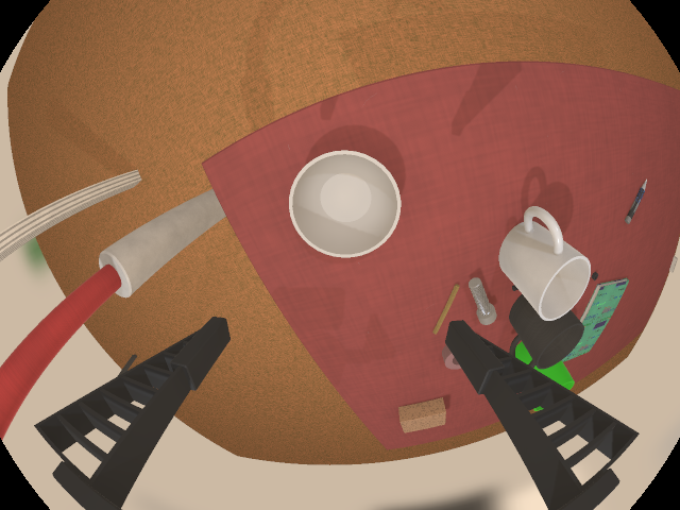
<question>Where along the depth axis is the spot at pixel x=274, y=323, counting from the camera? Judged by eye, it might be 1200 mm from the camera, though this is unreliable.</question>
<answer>Roughly 1504 mm</answer>
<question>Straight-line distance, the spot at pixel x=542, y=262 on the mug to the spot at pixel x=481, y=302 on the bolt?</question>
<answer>Roughly 95 mm</answer>
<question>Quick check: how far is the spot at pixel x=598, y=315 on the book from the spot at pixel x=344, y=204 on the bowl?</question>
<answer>Roughly 539 mm</answer>
